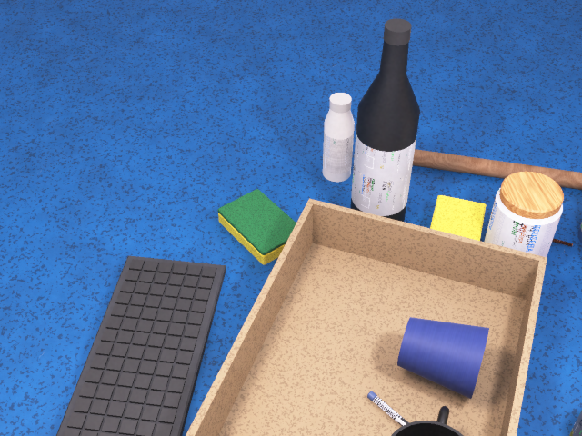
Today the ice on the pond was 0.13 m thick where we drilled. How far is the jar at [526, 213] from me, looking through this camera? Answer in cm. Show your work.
Actual size: about 7.9 cm
Edges: (493, 203), (560, 219)
Size in pixels = sqrt((560 - 493)^2 + (219 - 203)^2) = 69 px
Focal length: about 750 px
Distance from the camera = focal length * actual size / size in pixels = 750 * 7.9 / 69 = 85.9 cm
